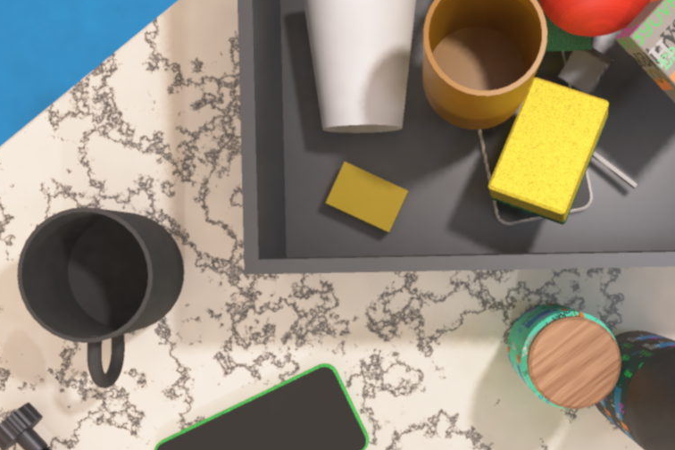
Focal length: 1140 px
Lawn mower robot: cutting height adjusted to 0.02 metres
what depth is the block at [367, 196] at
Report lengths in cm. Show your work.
Physical size: about 3.3 cm
Opposite edges: (357, 217), (376, 176)
Size in the image = sqrt((376 - 357)^2 + (217 - 176)^2) = 45 px
Depth = focal length * physical size / size in the image = 1140 * 3.3 / 45 = 83.6 cm
